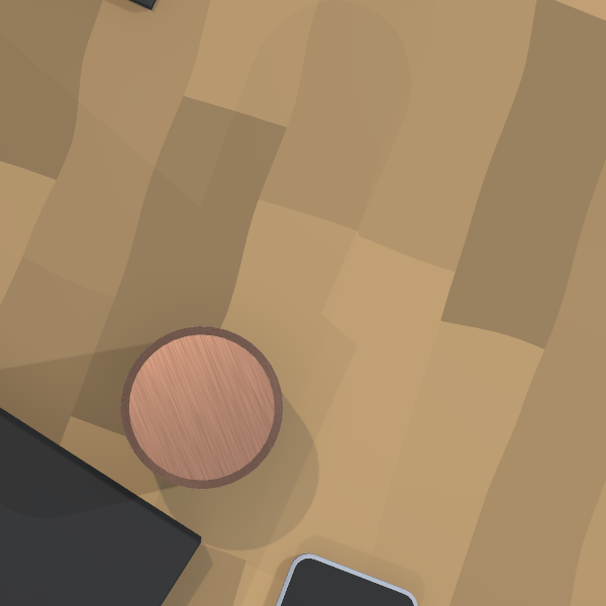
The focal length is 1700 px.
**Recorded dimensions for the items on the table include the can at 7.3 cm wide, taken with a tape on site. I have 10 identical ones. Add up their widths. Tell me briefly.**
It works out to 73 cm.

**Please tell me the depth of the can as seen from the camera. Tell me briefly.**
The range from the camera to the can is 77 cm.

